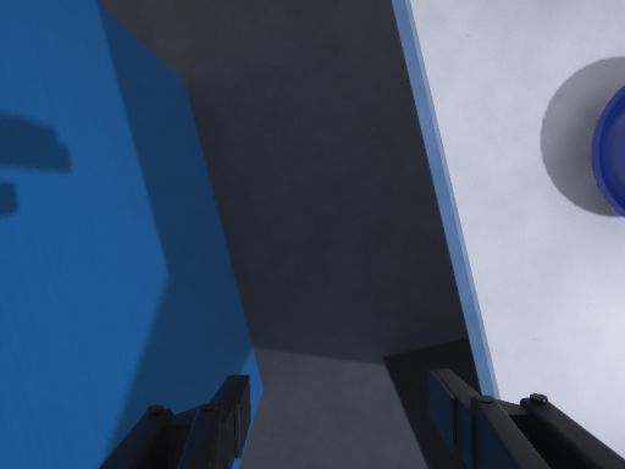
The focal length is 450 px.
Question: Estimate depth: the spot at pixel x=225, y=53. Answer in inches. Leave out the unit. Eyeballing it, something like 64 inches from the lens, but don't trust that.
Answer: 37.9

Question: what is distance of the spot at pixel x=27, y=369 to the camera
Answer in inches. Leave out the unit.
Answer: 12

